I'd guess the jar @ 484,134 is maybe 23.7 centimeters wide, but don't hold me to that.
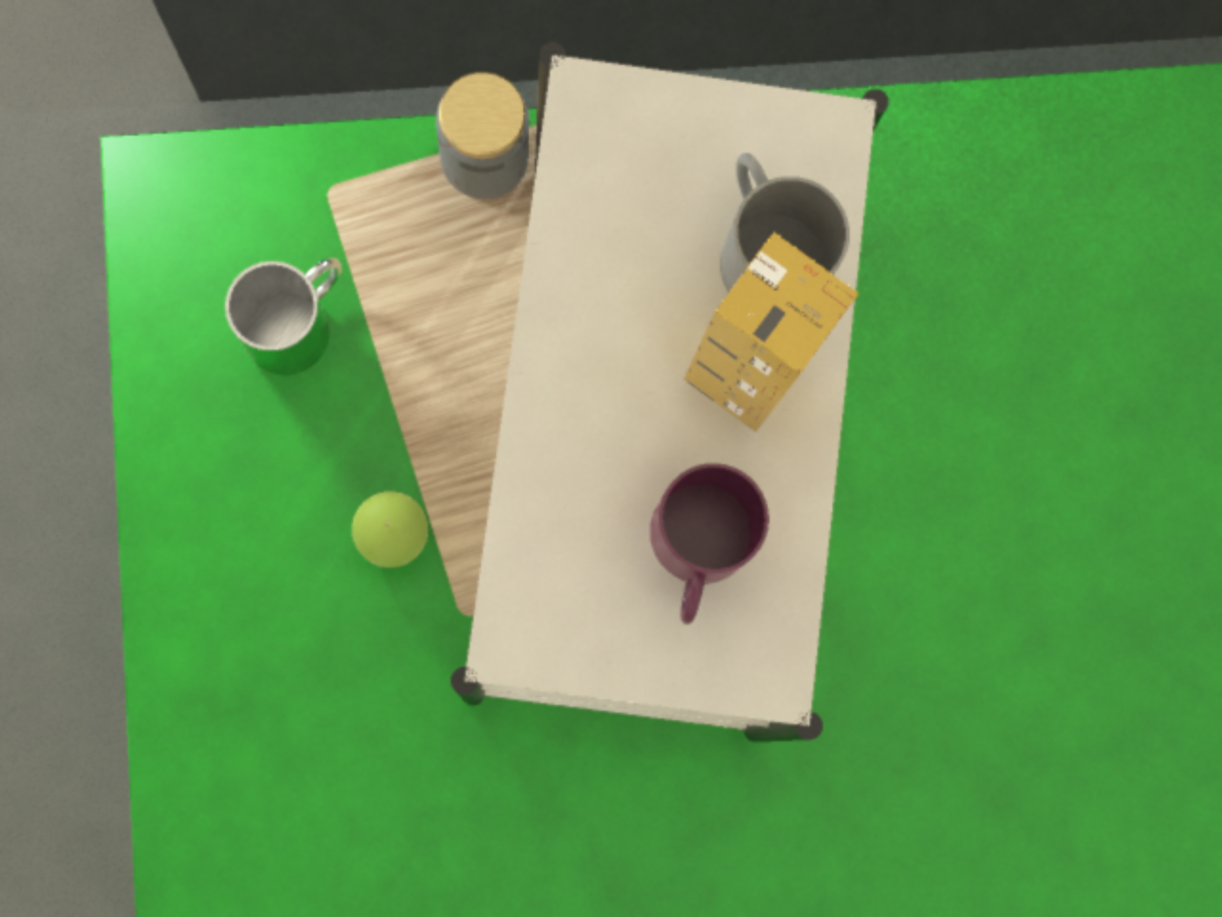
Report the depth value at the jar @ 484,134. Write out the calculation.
Real span ≈ 8.2 cm
Endpoints: (438, 135), (527, 135)
Span in the image = 527 - 438 = 89 px
Focal length ≈ 1760 px
Distance from the camera = focal length · real span / span in the image = 1760 · 8.2 / 89 = 162.2 cm
